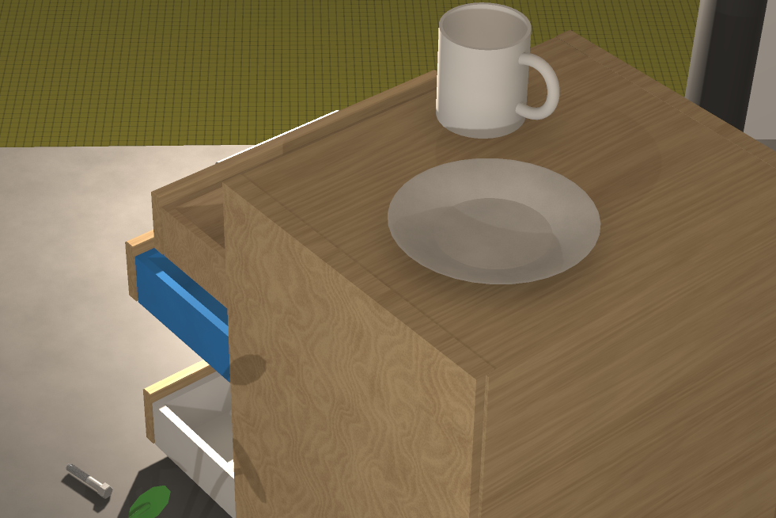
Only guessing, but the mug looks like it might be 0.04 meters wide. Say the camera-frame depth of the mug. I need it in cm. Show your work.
True span ≈ 9.7 cm
Edge pixels: (437, 68), (555, 72)
Apparent span = √((555 − 437)² + (72 − 68)²) = 118 px
Focal length ≈ 2050 px
Depth = focal length × true span / apparent span = 2050 × 9.7 / 118 = 168.5 cm
